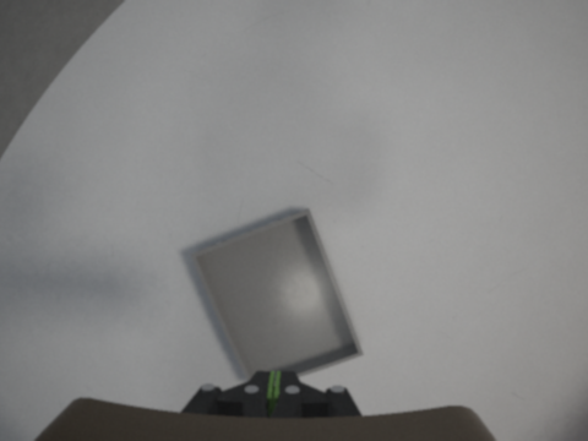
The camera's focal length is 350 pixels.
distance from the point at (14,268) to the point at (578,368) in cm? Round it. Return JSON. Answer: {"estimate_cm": 66}
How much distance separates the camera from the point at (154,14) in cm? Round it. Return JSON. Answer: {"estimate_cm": 28}
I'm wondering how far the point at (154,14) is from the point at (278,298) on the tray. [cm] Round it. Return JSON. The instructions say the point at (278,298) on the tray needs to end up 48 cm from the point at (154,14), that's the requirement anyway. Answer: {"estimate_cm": 29}
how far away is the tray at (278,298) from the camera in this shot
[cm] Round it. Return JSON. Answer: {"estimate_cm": 29}
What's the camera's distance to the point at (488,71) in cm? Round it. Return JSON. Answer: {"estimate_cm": 27}
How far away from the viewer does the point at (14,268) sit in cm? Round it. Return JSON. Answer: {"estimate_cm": 30}
